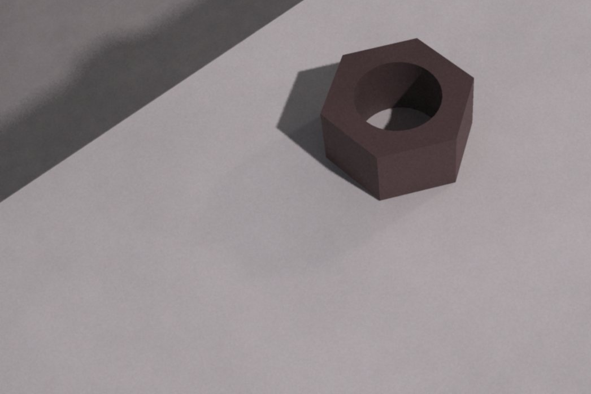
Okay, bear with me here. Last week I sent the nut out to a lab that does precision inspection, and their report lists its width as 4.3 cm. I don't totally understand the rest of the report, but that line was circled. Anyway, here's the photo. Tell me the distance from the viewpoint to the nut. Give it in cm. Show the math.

Physical size = 4.3 cm (given)
Edge pixels: (323, 136), (472, 102)
Size in the image = sqrt((472 - 323)^2 + (136 - 102)^2) = 153 px
Focal length: about 1140 px
Depth = focal length * physical size / size in the image = 1140 * 4.3 / 153 = 32.0 cm
